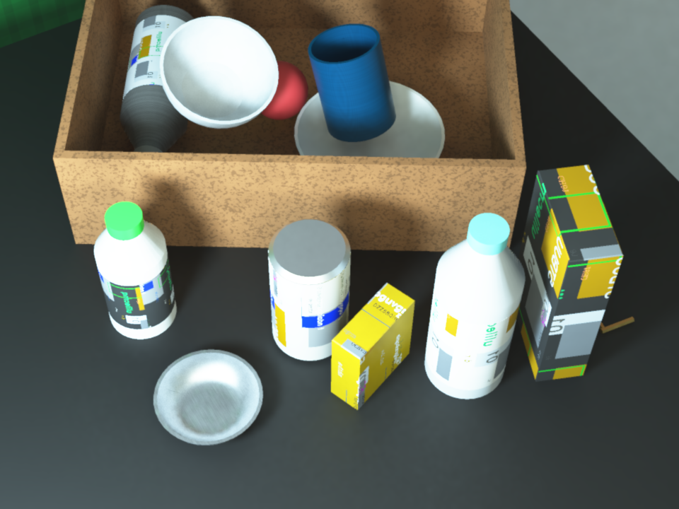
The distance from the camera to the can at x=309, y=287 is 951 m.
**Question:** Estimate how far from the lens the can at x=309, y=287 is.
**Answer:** 951 m can't be right. It looks like about 951 millimeters.

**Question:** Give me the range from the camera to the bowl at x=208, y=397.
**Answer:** 1016 millimeters

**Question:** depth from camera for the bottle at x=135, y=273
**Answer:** 980 millimeters

